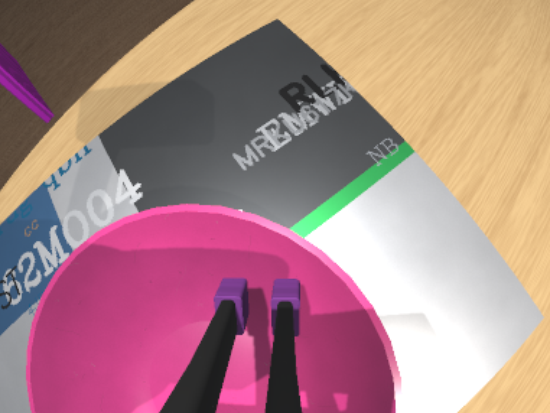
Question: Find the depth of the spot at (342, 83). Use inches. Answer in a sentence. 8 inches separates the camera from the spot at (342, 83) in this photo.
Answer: Along the camera's viewing axis, the spot at (342, 83) is 8 inches out.

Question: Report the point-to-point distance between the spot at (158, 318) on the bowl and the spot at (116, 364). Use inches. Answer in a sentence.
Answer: The distance from the spot at (158, 318) on the bowl to the spot at (116, 364) is 1.4 inches.

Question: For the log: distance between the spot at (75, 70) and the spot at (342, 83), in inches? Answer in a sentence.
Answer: The straight-line distance between the spot at (75, 70) and the spot at (342, 83) is 54.7 inches.

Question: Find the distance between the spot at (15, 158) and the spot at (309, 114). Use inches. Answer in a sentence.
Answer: In the real scene, the spot at (15, 158) and the spot at (309, 114) are separated by 54.5 inches, point to point.

